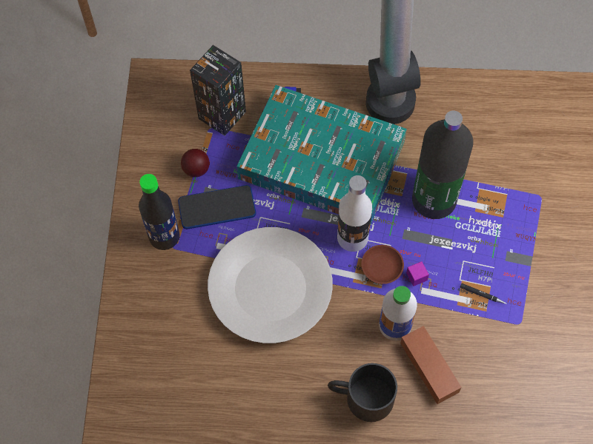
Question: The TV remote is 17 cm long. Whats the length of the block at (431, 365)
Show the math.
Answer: Distance from the camera ≈ 194.6 cm
Edge pixels: (411, 332), (450, 397)
Size in the image = sqrt((450 - 411)^2 + (397 - 332)^2) = 76 px
Focal length ≈ 1080 px
Actual size = distance from the camera * size in the image / focal length = 194.6 * 76 / 1080 = 13.7 cm
